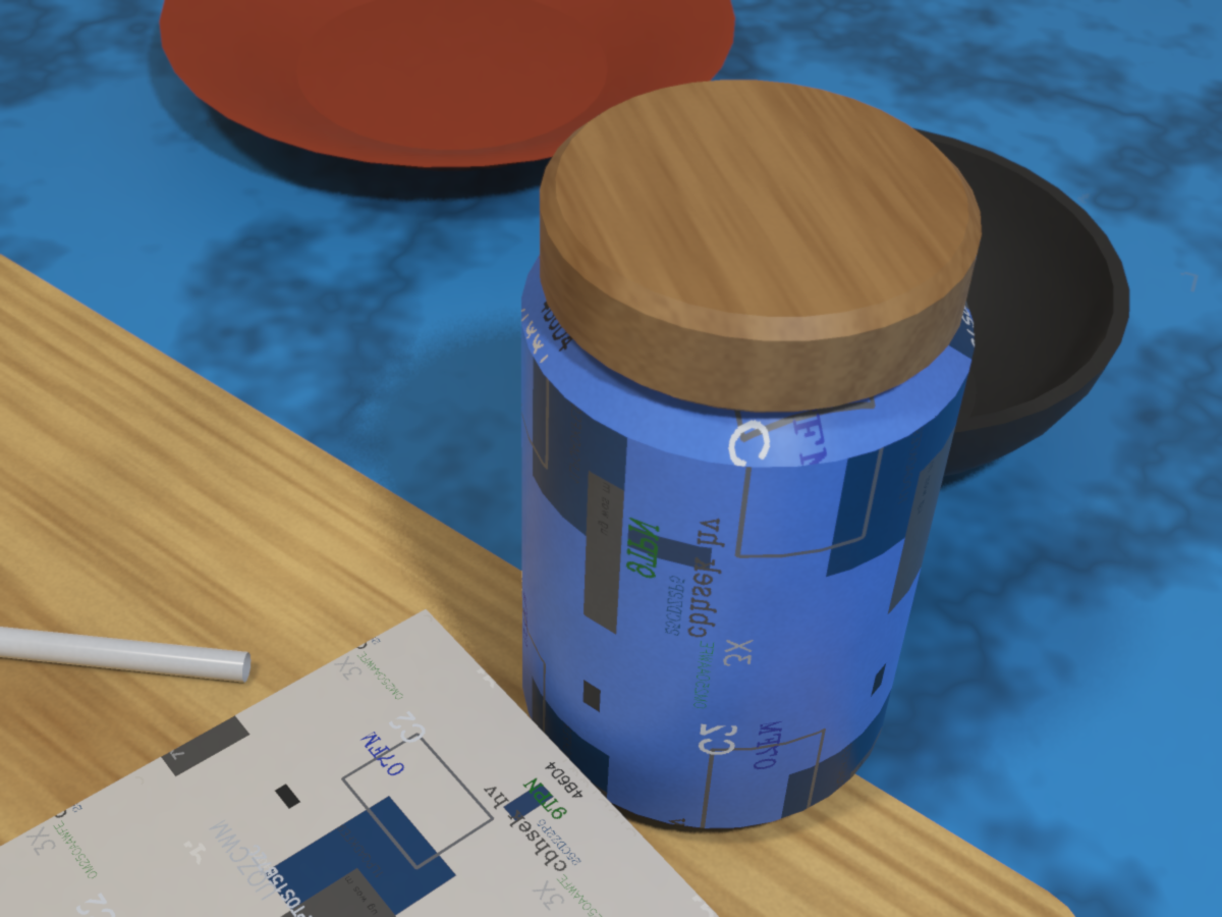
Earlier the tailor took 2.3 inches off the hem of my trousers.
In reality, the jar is 2.3 inches wide.
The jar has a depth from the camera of 8 inches.
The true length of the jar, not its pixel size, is 4.4 inches.
